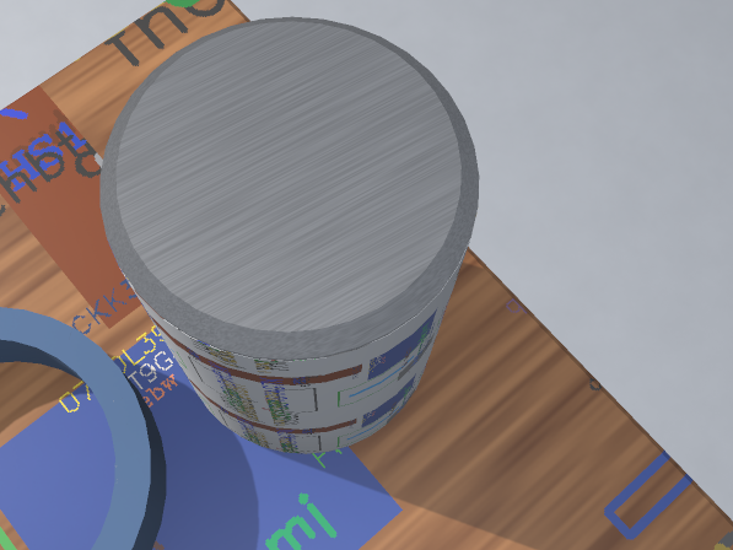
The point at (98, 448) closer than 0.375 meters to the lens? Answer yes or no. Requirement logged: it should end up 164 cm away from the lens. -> Yes
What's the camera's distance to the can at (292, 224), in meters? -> 0.173
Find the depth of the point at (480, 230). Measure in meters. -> 1.277
